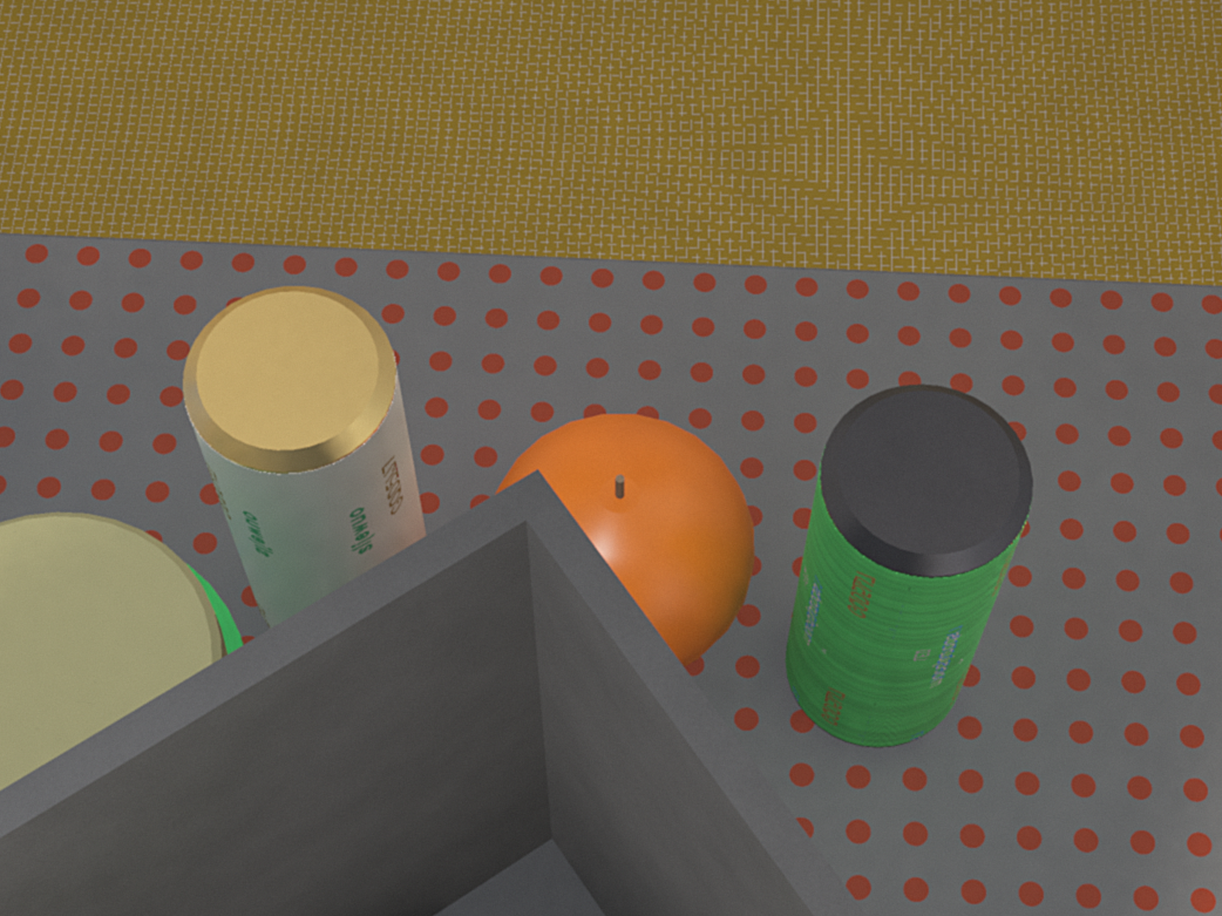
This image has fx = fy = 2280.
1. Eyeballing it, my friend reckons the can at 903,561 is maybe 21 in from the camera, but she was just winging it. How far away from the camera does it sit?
Roughly 21.7 in
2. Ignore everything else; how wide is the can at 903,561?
Roughly 2 in
